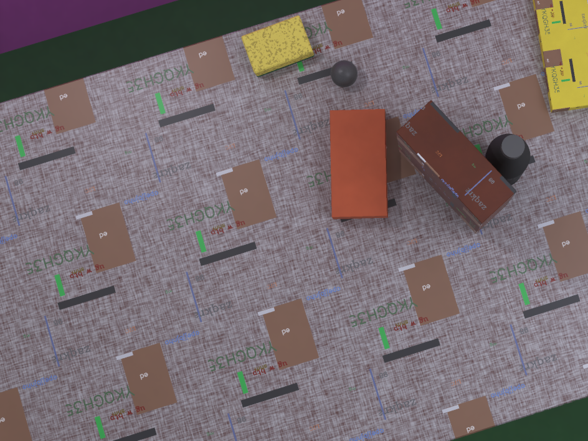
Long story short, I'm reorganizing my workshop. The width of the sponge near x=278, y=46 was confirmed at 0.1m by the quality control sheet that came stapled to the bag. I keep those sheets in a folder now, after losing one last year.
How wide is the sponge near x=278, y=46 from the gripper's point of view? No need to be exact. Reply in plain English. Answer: The sponge near x=278, y=46 measures 0.1m across.
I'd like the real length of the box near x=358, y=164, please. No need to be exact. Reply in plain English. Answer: The true length of the box near x=358, y=164, not its pixel size, is 0.2m.
